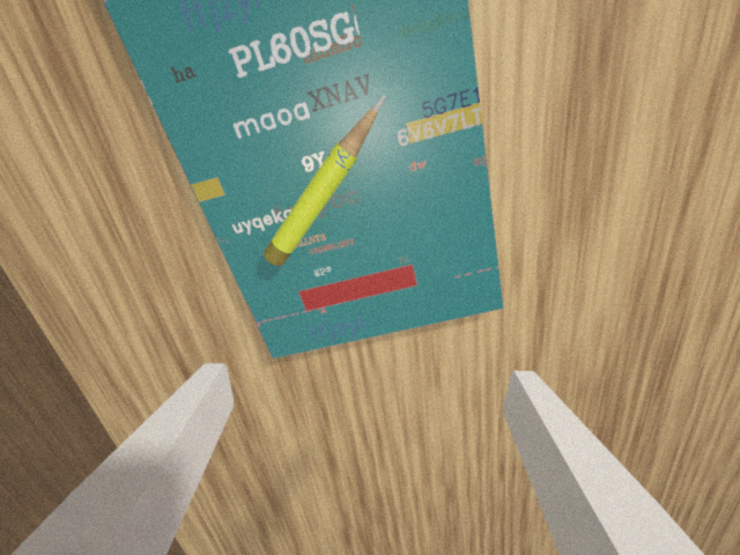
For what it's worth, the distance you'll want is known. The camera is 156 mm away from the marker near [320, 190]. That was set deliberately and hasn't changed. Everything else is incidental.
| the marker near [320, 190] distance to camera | 156 mm. |
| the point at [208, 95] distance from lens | 150 mm. |
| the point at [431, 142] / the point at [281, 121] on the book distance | 68 mm. |
